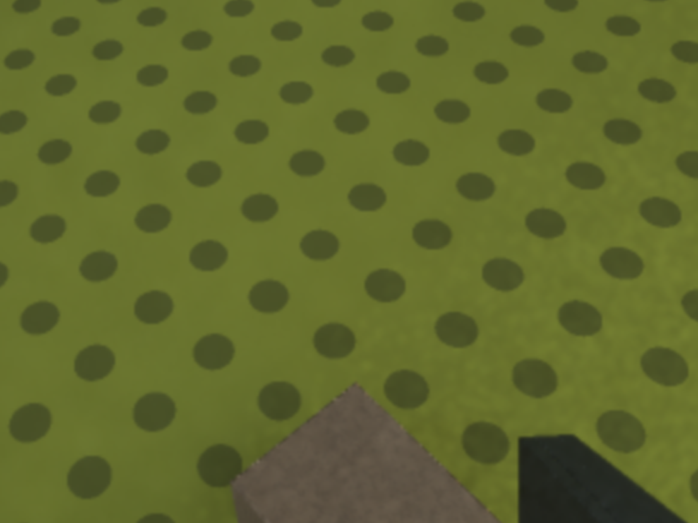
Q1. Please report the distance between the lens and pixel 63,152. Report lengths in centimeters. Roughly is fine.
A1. approx. 31 cm

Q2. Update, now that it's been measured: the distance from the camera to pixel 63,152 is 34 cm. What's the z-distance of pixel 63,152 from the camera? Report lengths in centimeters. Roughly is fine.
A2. 34 cm

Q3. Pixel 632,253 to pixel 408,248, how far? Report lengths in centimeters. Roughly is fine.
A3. approx. 7 cm

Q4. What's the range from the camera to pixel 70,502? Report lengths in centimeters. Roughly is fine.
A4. approx. 26 cm

